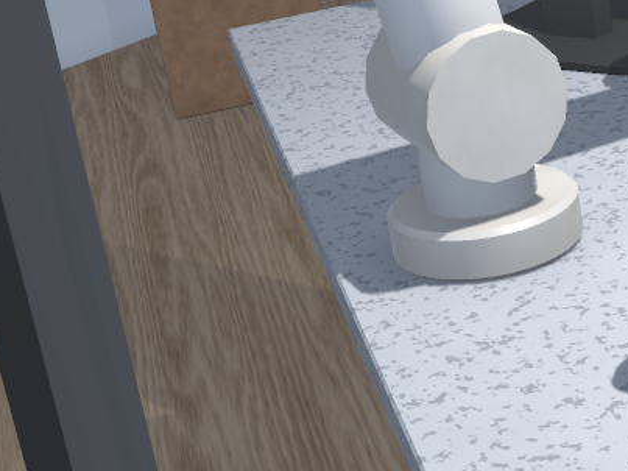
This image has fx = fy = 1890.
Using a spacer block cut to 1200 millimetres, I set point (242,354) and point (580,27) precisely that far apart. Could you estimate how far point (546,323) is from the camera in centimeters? The z-distance from the camera to point (546,323) is 89.9 centimeters.
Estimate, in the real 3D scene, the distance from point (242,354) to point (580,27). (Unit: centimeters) The 3D distance between point (242,354) and point (580,27) comes to 120 centimeters.
